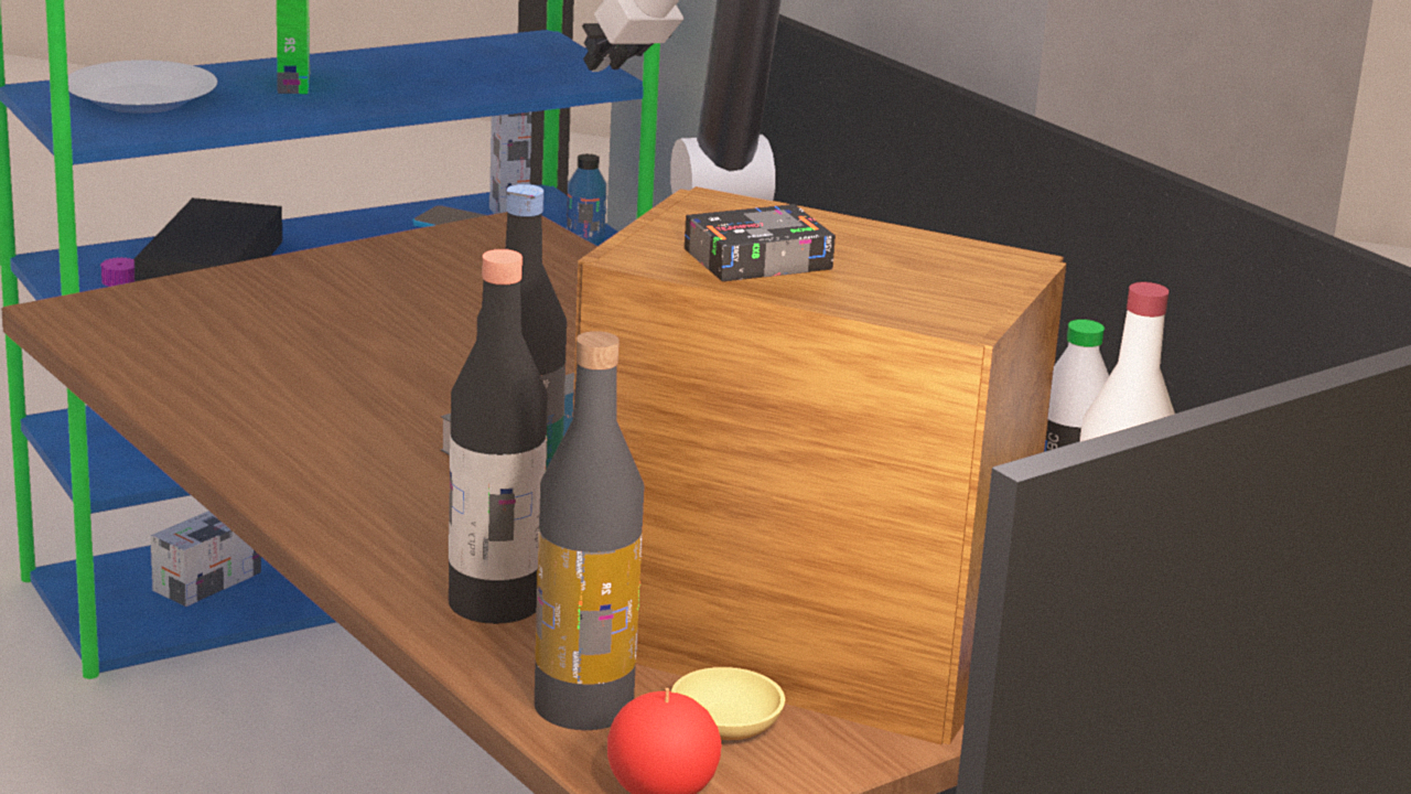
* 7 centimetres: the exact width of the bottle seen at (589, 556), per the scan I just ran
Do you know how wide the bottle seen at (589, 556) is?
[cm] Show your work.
True span ≈ 7.0 cm, as given
No estimate is needed, so the answer is 7.0 cm.
